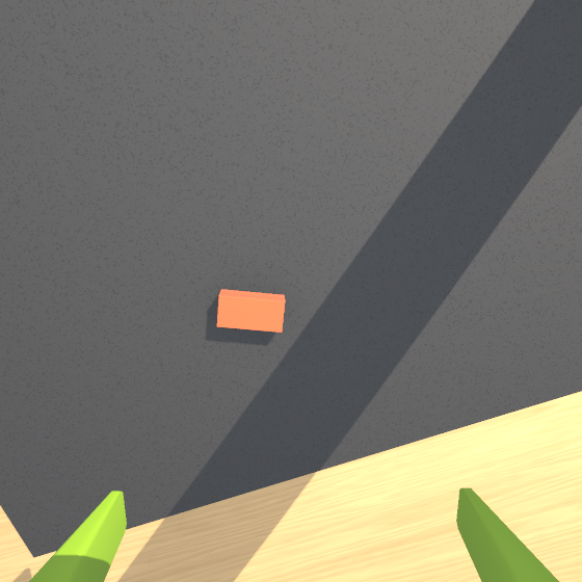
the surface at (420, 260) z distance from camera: 32.3 cm
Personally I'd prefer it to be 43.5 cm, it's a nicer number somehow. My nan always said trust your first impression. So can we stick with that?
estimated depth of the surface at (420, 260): 32.3 cm
